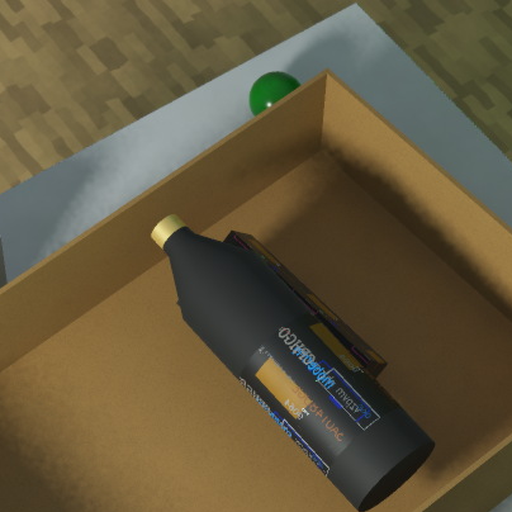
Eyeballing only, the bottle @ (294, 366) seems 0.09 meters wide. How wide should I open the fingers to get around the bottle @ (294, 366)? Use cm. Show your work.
Depth ≈ 175.5 cm
Endpoints: (244, 387), (319, 318)
Apparent size = sqrt((319 - 244)^2 + (387 - 318)^2) = 102 px
Focal length ≈ 2030 px
Real size = depth * apparent size / focal length = 175.5 * 102 / 2030 = 8.8 cm
